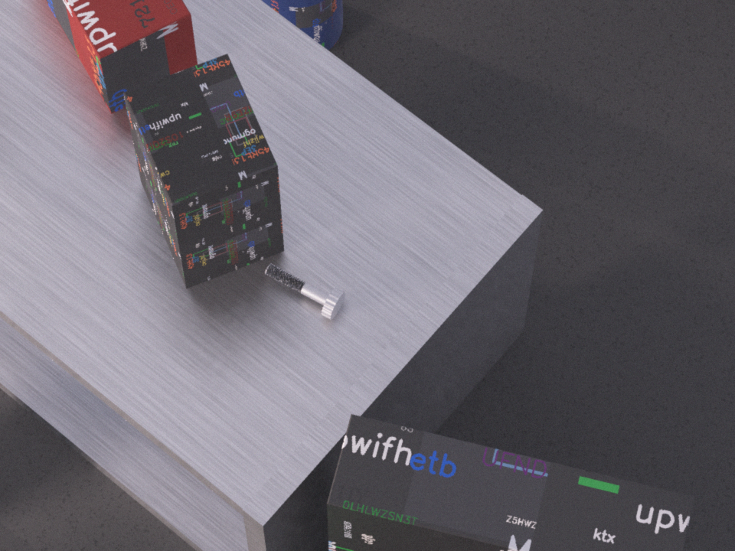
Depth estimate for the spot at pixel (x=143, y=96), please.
Roughly 4.8 feet from the viewpoint.
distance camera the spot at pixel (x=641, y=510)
It's 4.7 feet away.
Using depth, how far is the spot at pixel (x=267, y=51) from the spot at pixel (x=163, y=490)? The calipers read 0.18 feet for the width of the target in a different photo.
Looks like 1 foot.
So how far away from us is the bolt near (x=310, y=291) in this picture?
It's 5.1 feet away.
